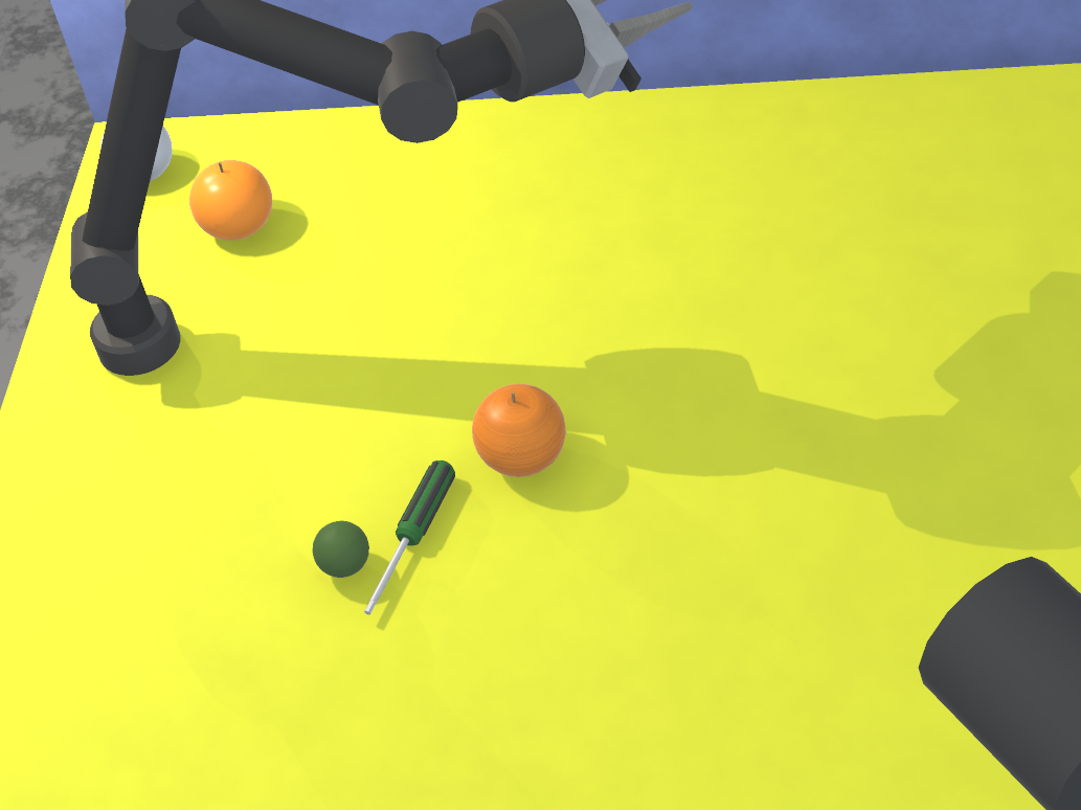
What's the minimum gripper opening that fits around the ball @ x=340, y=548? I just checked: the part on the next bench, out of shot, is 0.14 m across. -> approximately 0.04 m
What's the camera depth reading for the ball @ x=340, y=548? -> approximately 1.29 m
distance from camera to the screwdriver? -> approximately 1.32 m
